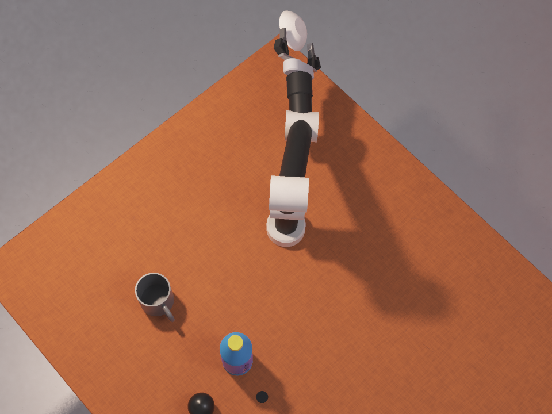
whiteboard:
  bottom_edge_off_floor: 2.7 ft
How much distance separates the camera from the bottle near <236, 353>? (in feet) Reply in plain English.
In camera coordinates, the bottle near <236, 353> has a depth of 5.4 ft.
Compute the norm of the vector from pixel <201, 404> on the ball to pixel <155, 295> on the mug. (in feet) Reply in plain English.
Measured point to point, pixel <201, 404> on the ball and pixel <155, 295> on the mug are 0.9 ft apart.
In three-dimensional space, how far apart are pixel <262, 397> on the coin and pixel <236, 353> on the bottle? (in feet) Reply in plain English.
From pixel <262, 397> on the coin to pixel <236, 353> on the bottle it is 0.5 ft.
